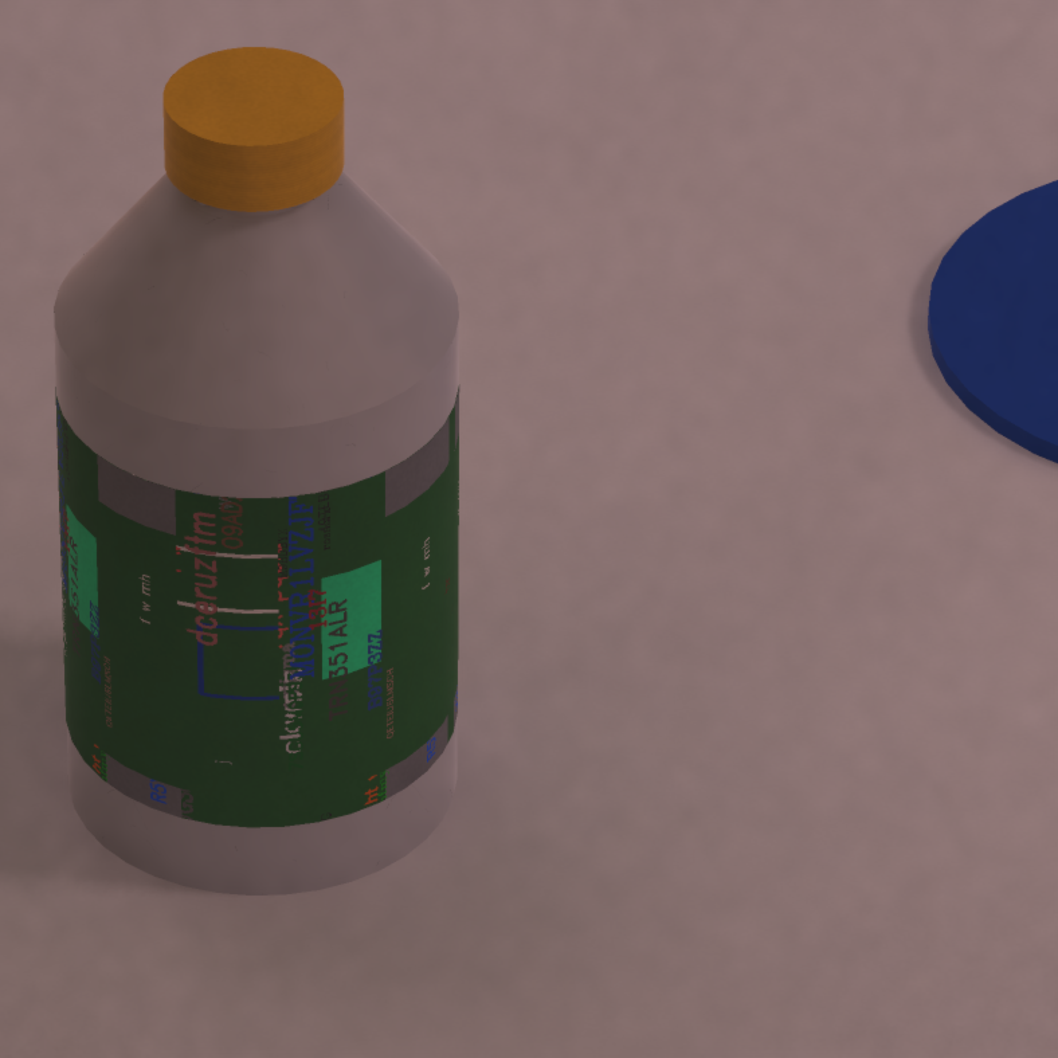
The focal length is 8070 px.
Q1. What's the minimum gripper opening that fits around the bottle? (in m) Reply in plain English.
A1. It measures about 0.07 m.

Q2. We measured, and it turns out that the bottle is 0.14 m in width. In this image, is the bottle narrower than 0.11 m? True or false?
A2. False

